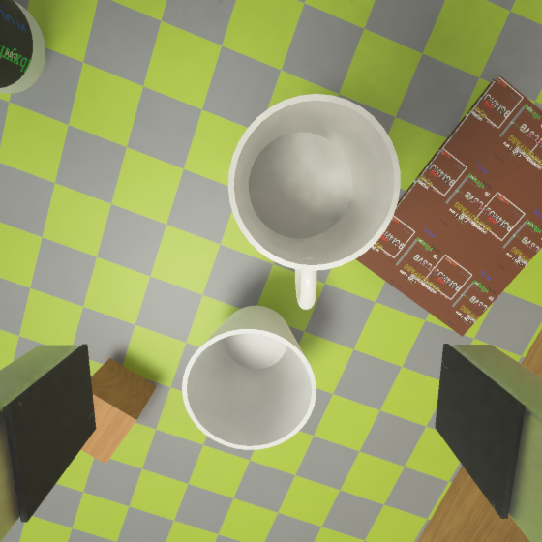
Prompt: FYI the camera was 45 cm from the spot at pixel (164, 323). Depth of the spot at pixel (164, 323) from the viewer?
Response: 45 cm

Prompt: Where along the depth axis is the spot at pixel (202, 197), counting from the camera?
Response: approximately 41.5 cm

